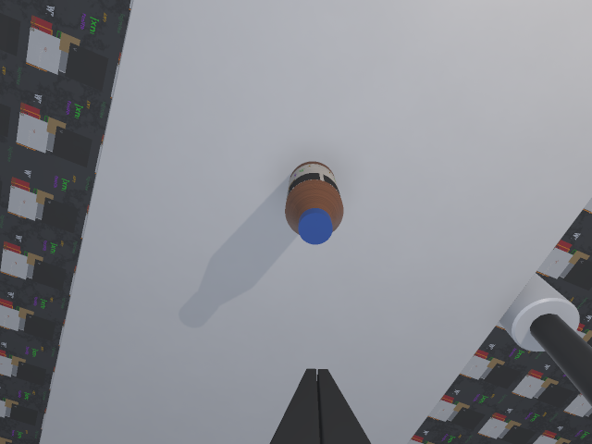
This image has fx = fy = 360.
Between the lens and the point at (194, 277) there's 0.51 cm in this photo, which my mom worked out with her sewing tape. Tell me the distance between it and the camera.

Roughly 0.505 metres. The 0.51 cm figure must have the wrong number or unit.

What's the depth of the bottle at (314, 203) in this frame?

0.331 metres

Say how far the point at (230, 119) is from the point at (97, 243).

0.25 metres

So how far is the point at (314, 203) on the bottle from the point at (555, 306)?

0.388 metres

